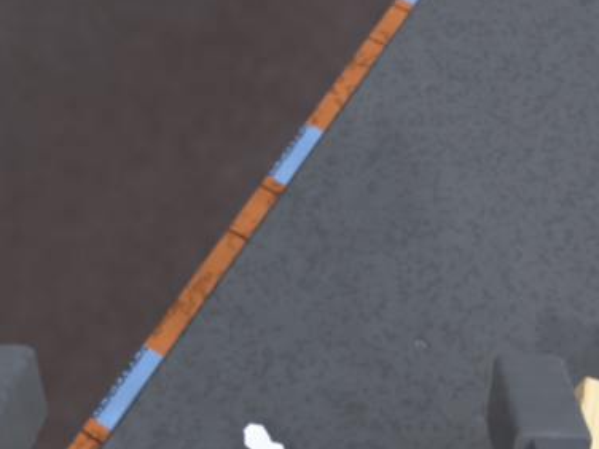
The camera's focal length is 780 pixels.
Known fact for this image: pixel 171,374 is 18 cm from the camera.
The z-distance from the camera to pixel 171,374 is 18 cm.
